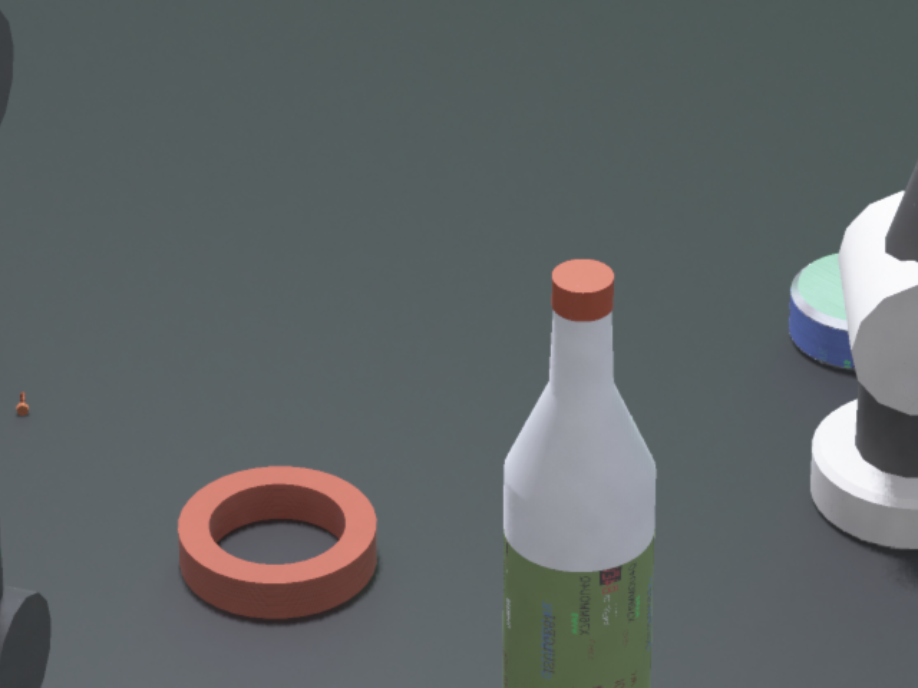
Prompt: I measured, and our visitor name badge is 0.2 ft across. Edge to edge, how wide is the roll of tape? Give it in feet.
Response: Around 0.4 ft.

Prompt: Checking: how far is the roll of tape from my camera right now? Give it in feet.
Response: Around 8 ft.

